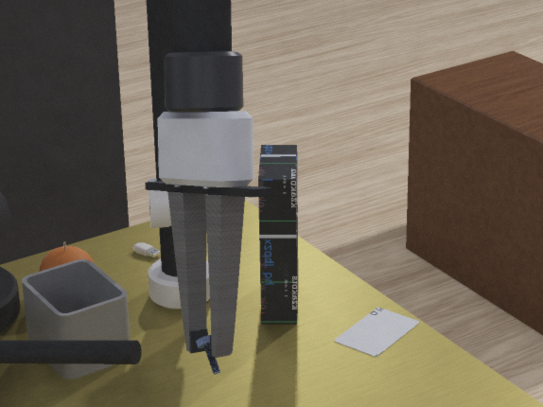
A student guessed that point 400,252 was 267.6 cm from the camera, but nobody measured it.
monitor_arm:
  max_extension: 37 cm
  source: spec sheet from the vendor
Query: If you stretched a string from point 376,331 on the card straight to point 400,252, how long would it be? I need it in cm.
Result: 164.1 cm
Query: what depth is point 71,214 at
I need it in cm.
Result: 215.6 cm
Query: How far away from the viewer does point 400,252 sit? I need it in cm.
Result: 319.4 cm
